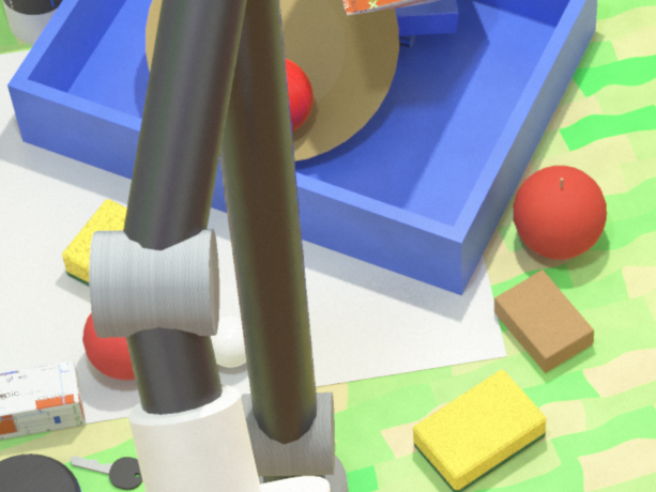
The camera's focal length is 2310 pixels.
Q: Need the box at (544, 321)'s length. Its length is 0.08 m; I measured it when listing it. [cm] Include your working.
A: Real size ≈ 8.0 cm (your figure)
Answer: 8.0 cm
